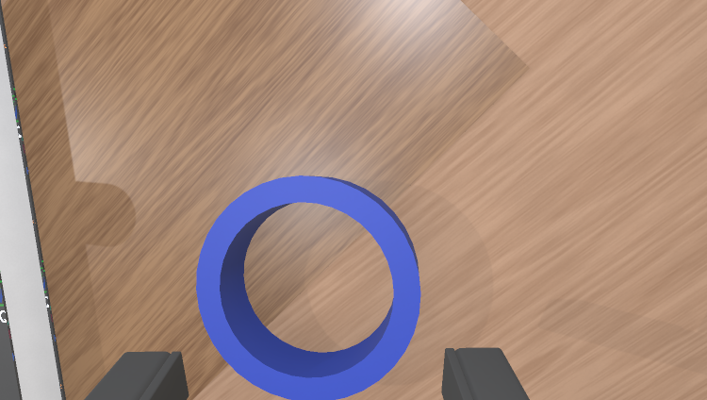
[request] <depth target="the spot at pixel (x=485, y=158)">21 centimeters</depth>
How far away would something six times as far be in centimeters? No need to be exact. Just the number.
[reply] 126
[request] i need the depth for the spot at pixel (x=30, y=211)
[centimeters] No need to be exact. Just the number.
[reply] 25
